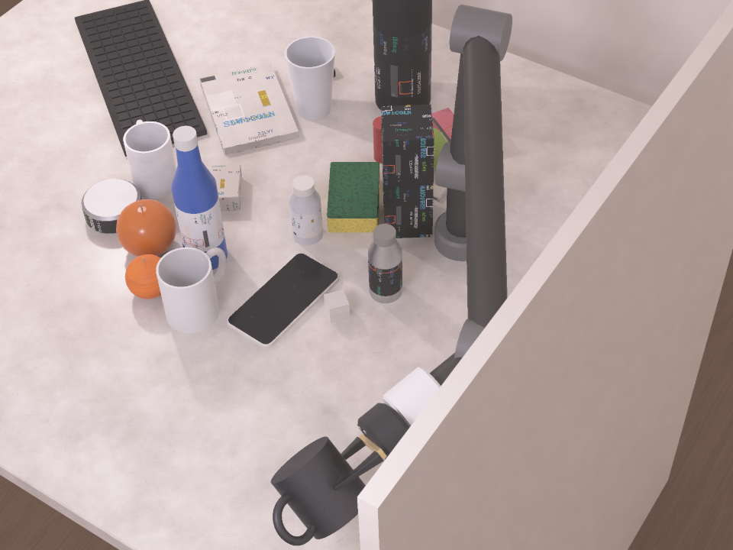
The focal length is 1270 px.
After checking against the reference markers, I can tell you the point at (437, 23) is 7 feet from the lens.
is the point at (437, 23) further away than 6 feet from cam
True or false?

True.

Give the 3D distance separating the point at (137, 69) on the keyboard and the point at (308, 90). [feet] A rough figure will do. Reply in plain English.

Straight line: 1 foot.

